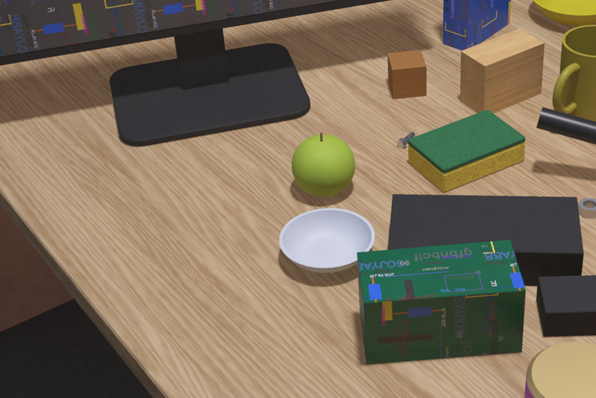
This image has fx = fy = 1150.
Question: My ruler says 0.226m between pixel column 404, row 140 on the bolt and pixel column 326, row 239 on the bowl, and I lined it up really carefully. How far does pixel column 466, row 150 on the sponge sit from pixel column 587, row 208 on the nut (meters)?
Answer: 0.172

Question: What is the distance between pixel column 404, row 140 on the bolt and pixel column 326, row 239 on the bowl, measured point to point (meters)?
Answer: 0.226

